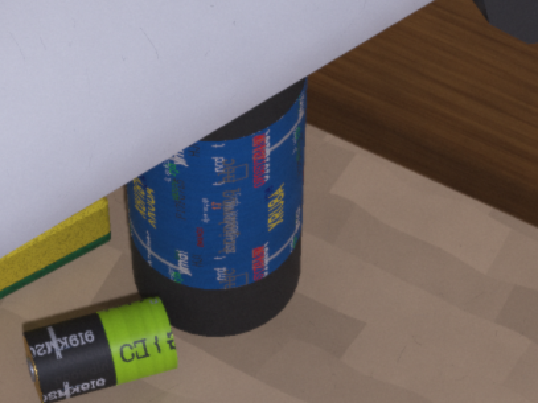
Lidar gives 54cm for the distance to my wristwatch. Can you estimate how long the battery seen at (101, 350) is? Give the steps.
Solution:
Depth ≈ 108.3 cm
Endpoints: (30, 369), (171, 330)
Span in the image = √((171 − 30)² + (369 − 330)²) = 146 px
Focal length ≈ 2530 px
Real span = depth × span in the image / focal length = 108.3 × 146 / 2530 = 6.2 cm
